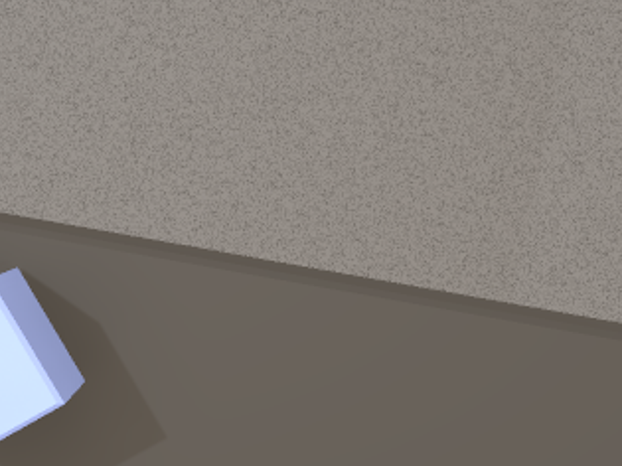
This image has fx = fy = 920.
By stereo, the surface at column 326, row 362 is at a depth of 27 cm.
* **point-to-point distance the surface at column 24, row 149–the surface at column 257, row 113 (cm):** 24.4
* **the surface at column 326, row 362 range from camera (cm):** 27
